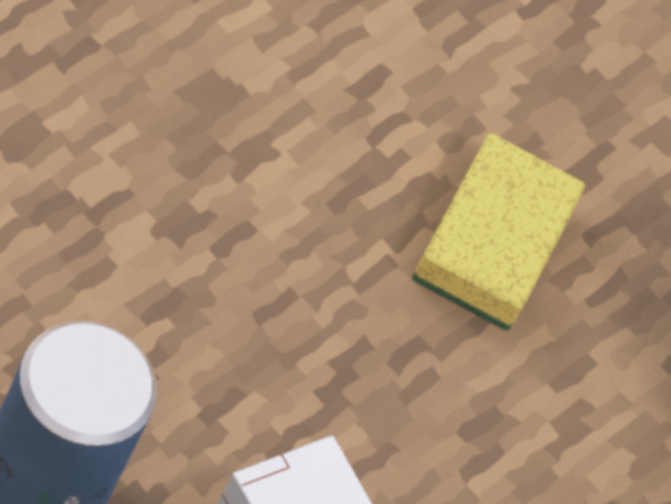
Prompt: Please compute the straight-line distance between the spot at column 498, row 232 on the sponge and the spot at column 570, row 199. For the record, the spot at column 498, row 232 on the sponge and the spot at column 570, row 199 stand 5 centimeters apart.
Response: 5 centimeters.

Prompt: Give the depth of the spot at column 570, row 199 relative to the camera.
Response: 324 centimeters.

